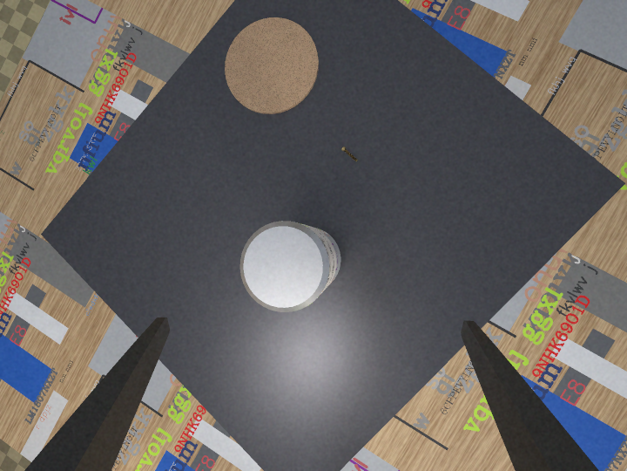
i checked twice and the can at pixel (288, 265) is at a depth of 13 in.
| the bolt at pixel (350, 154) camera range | 18.5 in |
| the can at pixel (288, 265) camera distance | 13 in |
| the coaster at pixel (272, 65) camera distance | 19.2 in |
